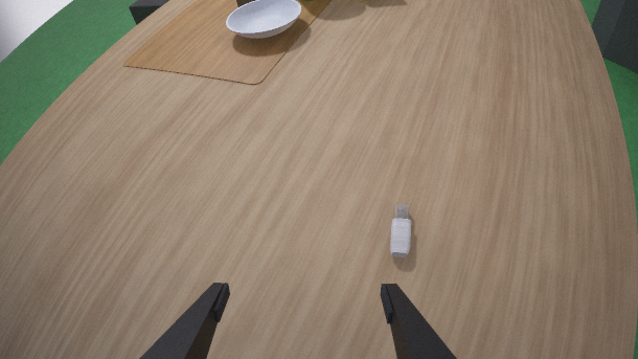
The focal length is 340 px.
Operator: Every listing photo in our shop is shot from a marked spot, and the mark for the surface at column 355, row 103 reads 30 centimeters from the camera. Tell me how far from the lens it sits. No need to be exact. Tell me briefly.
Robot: It's 30 centimeters.
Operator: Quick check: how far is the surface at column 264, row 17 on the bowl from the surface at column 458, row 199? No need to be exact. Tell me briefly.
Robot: Straight line: 33 centimeters.
